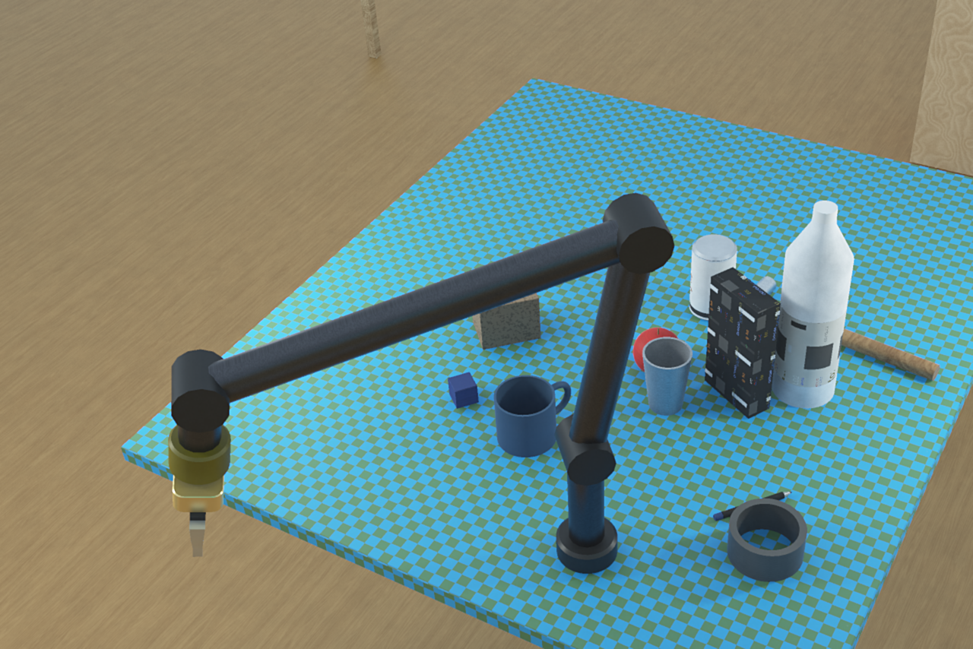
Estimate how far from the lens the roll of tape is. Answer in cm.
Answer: 152
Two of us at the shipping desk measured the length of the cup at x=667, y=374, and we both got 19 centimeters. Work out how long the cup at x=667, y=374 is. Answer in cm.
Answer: 19
